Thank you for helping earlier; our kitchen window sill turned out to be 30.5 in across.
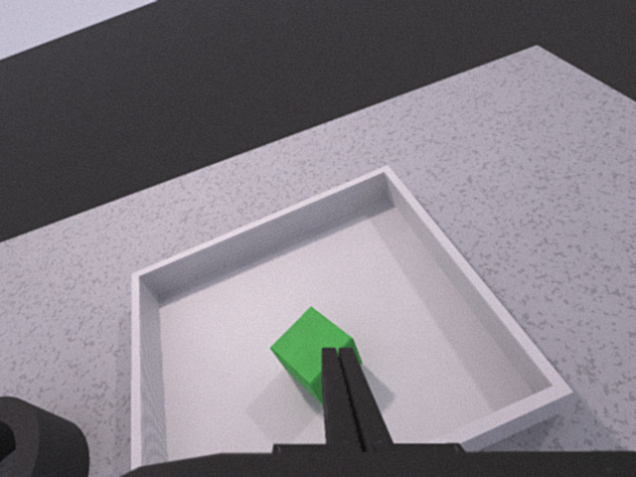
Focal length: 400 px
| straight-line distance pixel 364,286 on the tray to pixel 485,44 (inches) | 77.9 |
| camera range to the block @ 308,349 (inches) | 9.8 |
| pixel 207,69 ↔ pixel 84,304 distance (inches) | 96.1 |
